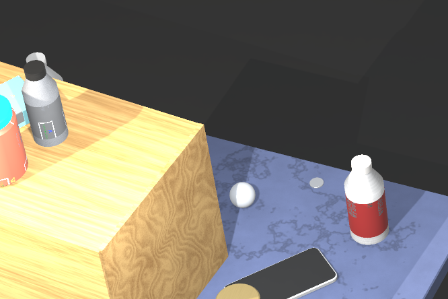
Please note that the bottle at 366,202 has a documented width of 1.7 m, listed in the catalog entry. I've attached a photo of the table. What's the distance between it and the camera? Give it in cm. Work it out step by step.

1.7 m can't be right, so I'll go by the picture.
Actual span ≈ 5.7 cm
Edge pixels: (346, 202), (385, 197)
Apparent span = sqrt((385 - 346)^2 + (202 - 197)^2) = 39 px
Focal length ≈ 2340 px
Depth = focal length * actual span / apparent span = 2340 * 5.7 / 39 = 342.0 cm
